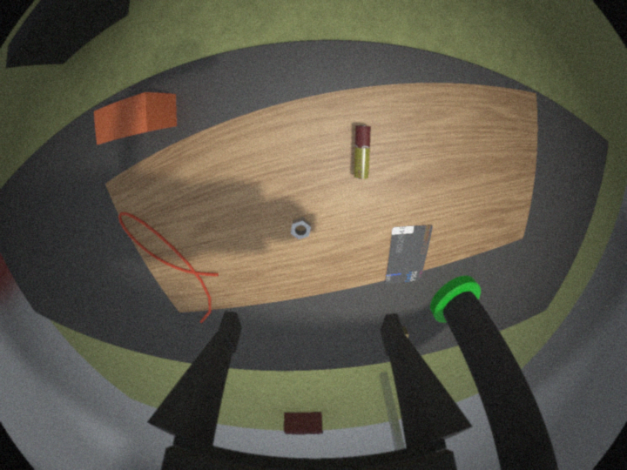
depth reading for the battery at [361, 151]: 0.192 m.
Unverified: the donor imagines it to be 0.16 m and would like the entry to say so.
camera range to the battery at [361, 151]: 0.192 m.
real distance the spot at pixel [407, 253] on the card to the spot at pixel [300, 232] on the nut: 0.135 m.
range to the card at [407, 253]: 0.265 m.
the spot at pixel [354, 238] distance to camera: 0.253 m.
